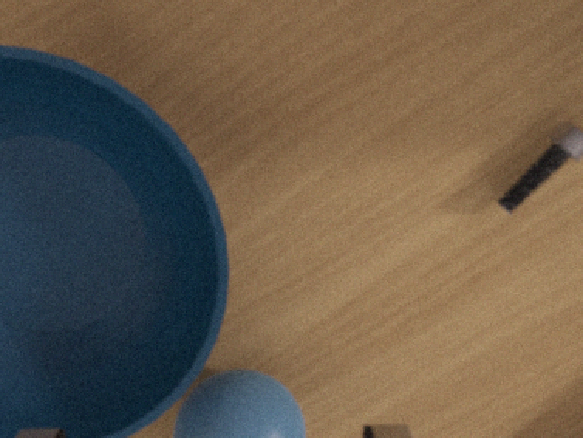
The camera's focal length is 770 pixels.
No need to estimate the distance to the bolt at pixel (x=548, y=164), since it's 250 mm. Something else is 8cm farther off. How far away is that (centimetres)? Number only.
33
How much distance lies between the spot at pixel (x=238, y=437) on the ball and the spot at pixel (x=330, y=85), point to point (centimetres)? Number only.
11.5
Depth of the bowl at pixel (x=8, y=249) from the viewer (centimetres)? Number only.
25.9
